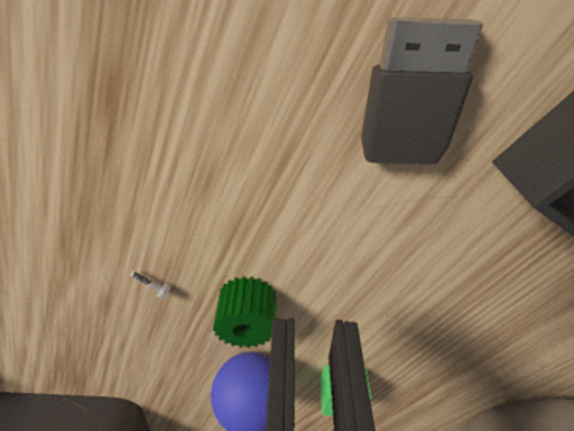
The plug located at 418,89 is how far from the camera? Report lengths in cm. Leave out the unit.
9.5

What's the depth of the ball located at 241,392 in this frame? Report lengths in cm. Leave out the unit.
16.5

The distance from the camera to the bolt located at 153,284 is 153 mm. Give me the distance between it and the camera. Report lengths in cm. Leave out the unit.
15.3

